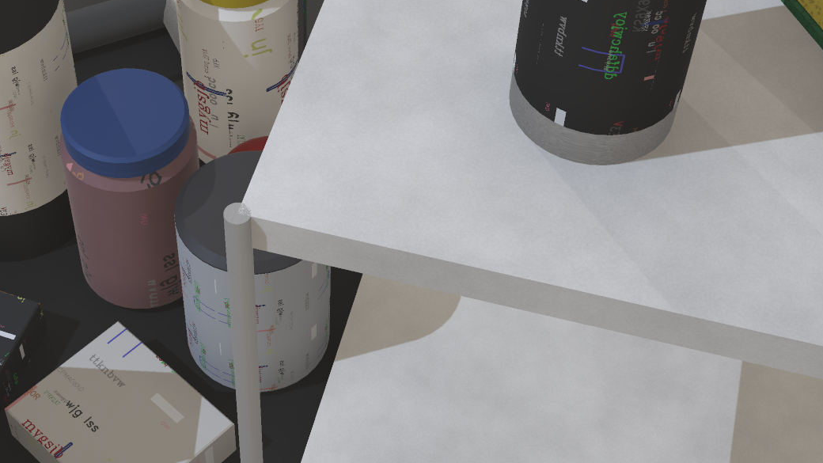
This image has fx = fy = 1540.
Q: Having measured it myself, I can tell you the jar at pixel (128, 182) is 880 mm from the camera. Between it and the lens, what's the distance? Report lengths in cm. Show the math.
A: Depth ≈ 88.0 cm (as stated)
No estimate is needed, so the answer is 88.0 cm.
